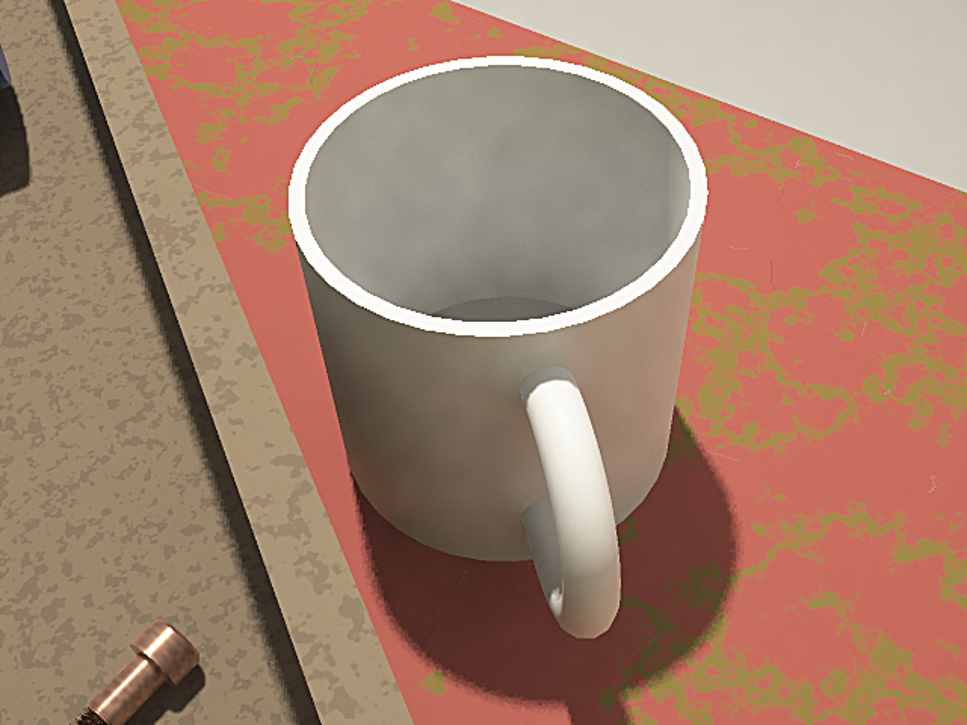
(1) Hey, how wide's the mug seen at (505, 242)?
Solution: ~74 millimetres
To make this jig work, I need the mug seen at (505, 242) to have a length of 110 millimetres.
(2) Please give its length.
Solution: ~107 millimetres
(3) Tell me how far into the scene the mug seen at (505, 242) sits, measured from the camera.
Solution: ~267 millimetres
